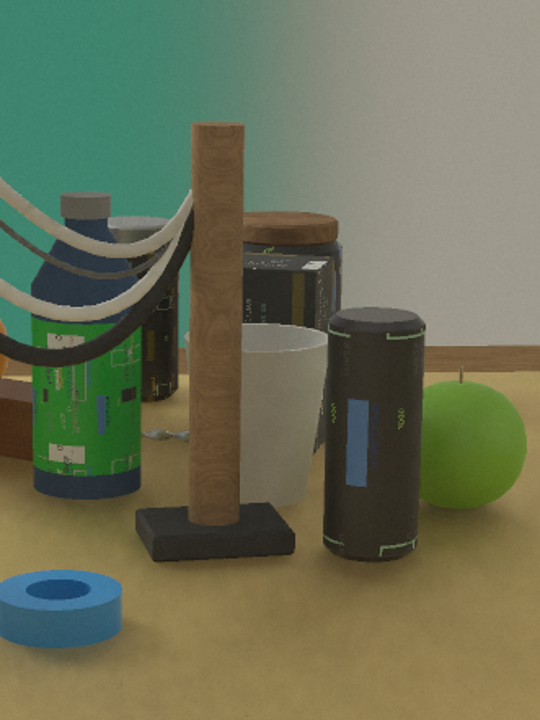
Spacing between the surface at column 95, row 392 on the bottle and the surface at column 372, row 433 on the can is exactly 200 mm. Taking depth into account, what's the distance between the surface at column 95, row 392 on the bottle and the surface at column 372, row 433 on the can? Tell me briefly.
Straight line: 200 mm.
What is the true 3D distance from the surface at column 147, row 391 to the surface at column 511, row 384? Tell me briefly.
292 mm
